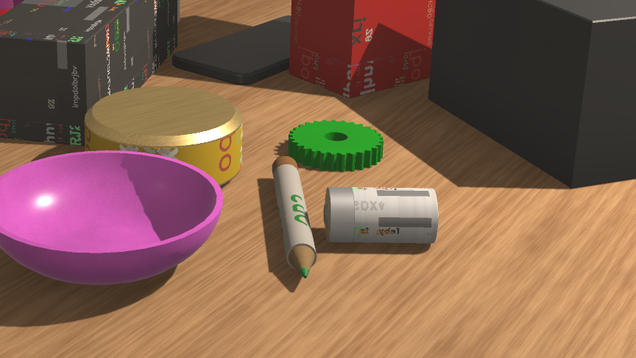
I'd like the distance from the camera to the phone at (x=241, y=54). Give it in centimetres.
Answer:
78.7 cm
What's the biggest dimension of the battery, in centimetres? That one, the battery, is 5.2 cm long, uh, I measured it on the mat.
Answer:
5.2 cm
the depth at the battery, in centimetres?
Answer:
51.7 cm
